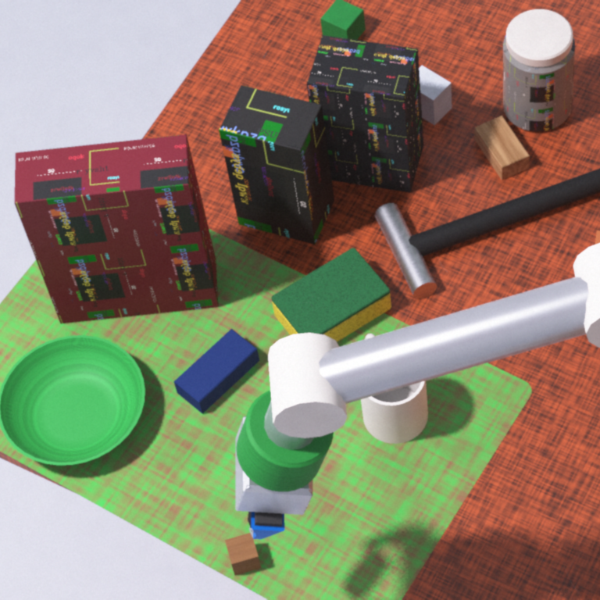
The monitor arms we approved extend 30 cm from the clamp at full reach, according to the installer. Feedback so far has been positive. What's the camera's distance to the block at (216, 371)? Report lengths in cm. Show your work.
Actual size ≈ 4.4 cm
Edges: (202, 355), (231, 386)
Apparent size = √((231 - 202)² + (386 - 355)²) = 42 px
Focal length ≈ 1840 px
Depth = focal length · actual size / apparent size = 1840 · 4.4 / 42 = 192.8 cm
